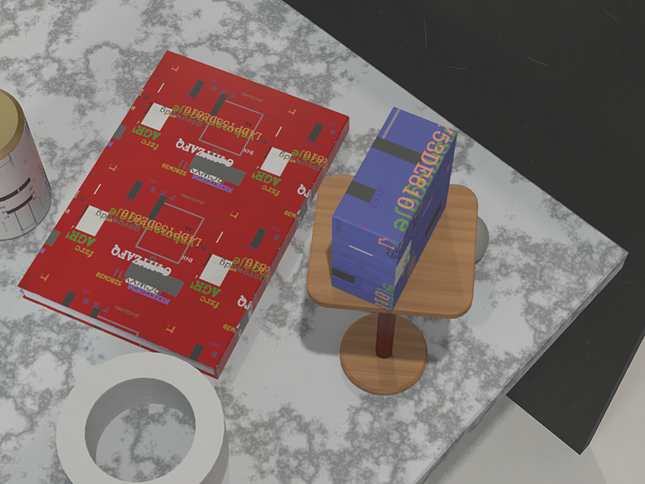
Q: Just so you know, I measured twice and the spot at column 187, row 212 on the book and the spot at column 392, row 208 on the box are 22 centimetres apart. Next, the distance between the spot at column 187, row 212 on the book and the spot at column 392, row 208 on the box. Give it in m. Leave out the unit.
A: 0.22
